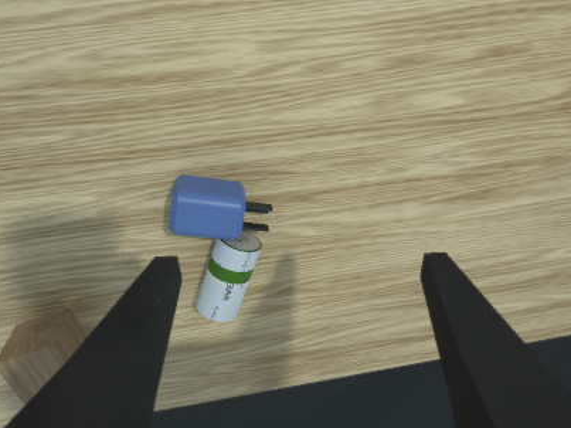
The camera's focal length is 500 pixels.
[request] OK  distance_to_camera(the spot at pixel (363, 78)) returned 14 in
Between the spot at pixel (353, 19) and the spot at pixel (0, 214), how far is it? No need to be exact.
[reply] The distance from the spot at pixel (0, 214) to the spot at pixel (353, 19) is 11 in.
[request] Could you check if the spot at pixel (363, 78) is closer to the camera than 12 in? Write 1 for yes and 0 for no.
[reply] 0
